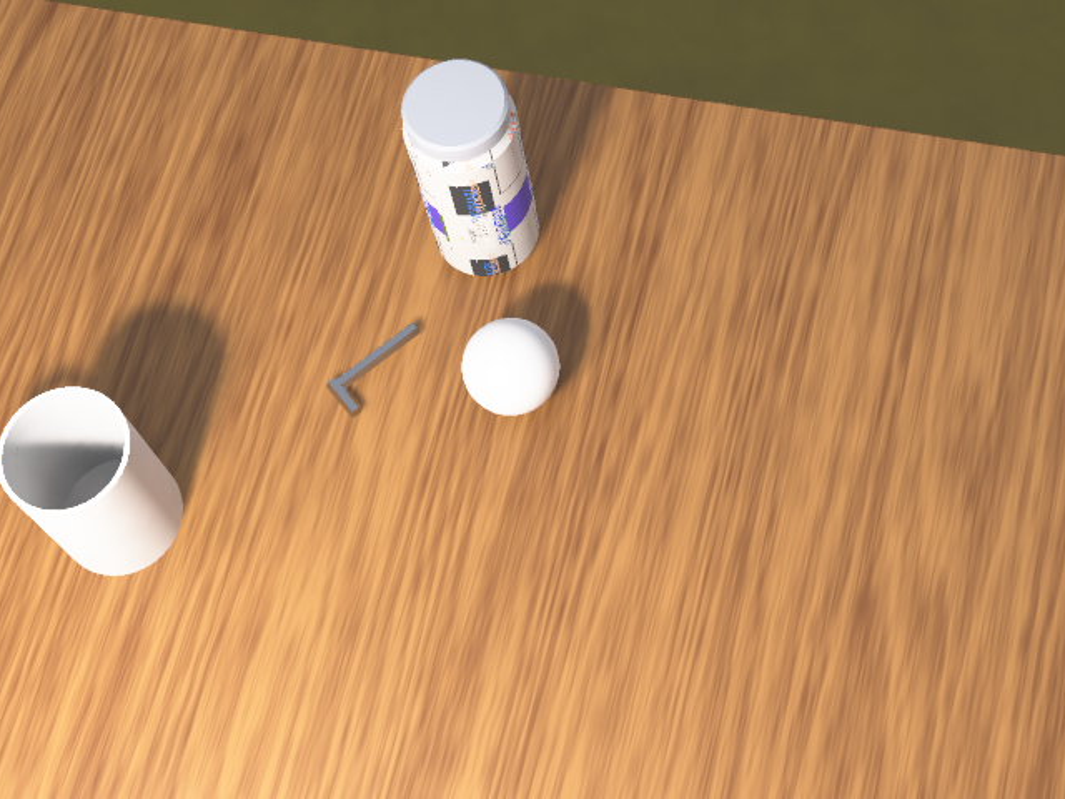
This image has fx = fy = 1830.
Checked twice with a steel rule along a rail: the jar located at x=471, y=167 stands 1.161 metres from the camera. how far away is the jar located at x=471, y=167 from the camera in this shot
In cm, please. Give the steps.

Depth = 116.1 cm, as given
Answer: 116.1 cm
